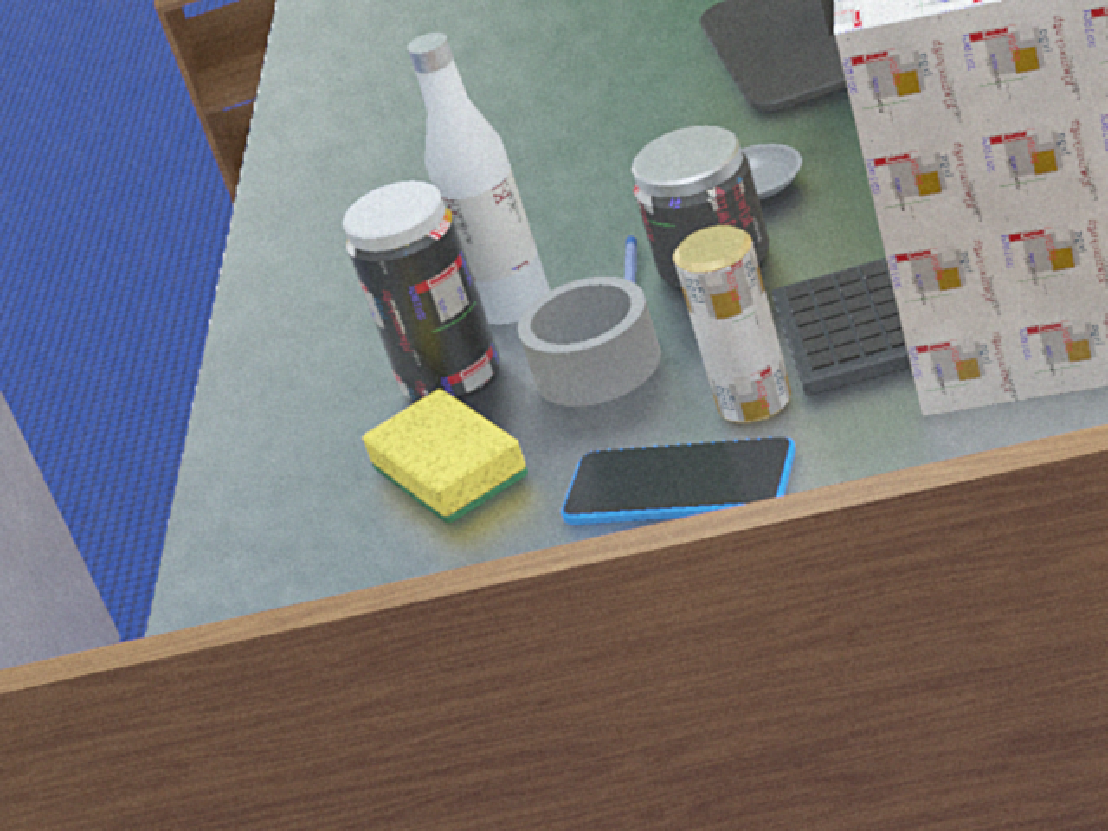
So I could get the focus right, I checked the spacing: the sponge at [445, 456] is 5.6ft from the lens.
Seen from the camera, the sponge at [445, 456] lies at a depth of 5.6ft.
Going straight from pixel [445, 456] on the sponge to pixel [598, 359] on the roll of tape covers 0.4ft.
